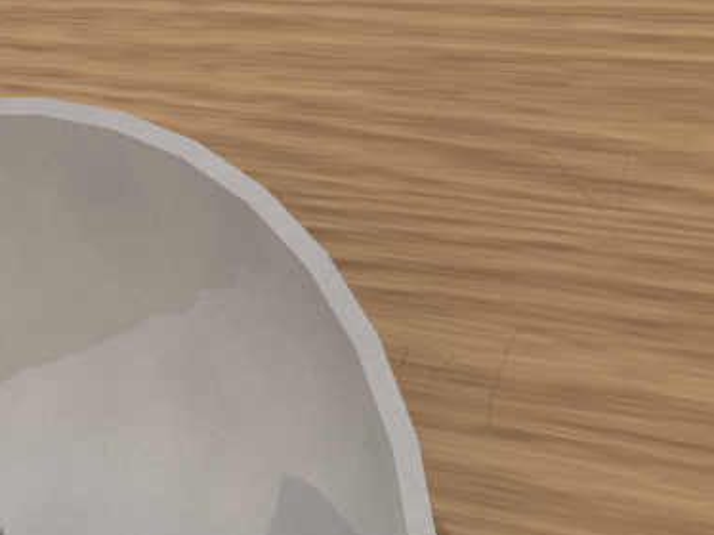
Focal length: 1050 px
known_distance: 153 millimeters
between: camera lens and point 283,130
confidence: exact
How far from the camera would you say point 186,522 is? Approx. 128 millimeters
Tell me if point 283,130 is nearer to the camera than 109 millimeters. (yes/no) No
